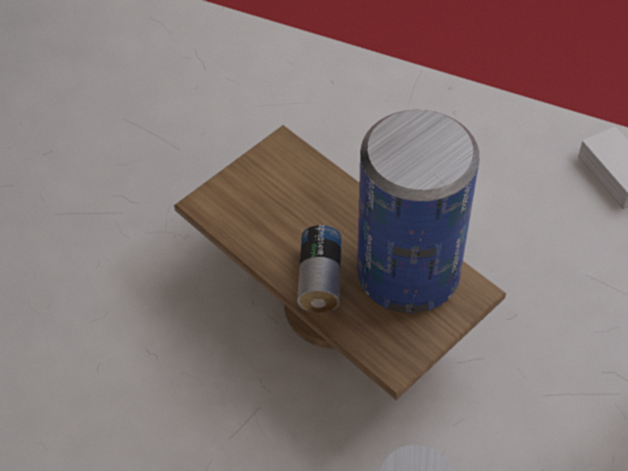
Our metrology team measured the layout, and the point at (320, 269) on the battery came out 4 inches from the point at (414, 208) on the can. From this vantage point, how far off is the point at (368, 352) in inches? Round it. about 26 inches
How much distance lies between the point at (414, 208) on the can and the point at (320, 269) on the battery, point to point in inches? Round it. 4 inches
